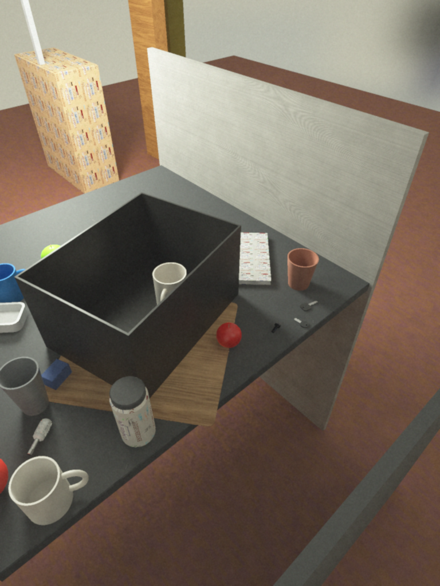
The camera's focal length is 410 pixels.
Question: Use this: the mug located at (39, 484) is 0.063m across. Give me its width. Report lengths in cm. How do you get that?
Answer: Actual size ≈ 6.3 cm (given)
There's nothing to calculate: the width is 6.3 cm.
